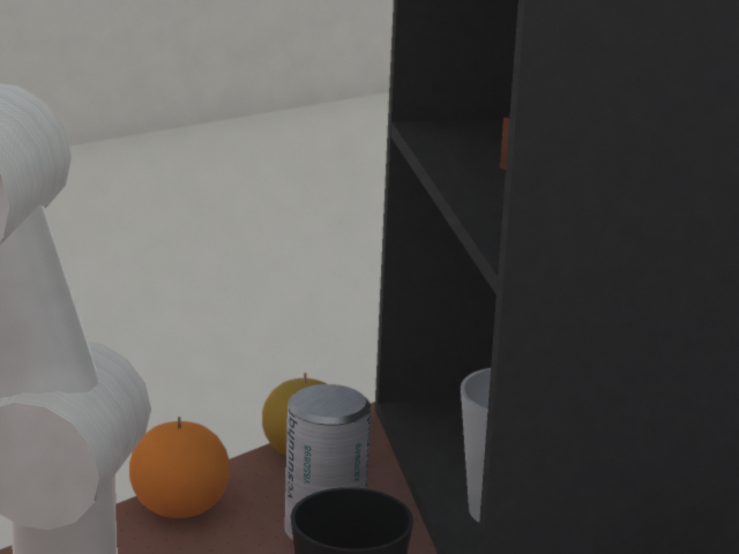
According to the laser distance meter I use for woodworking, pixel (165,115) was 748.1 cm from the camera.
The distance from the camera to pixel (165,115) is 748.1 cm.
